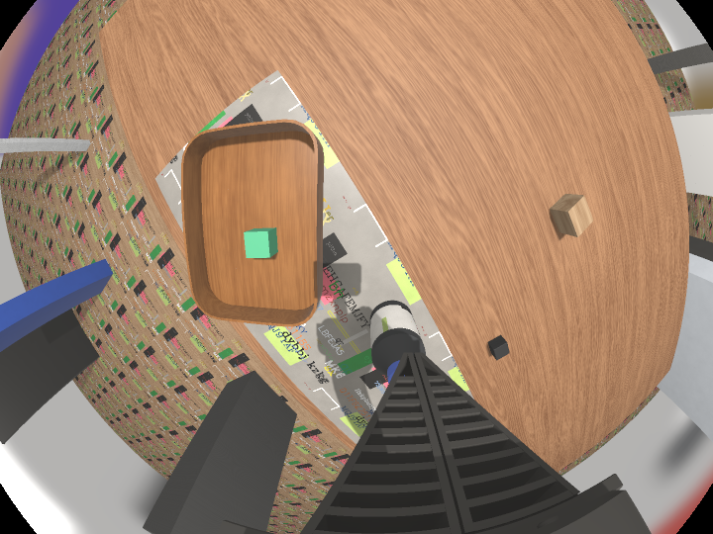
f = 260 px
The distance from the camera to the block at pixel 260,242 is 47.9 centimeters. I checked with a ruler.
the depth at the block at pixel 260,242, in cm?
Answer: 47.9 centimeters.
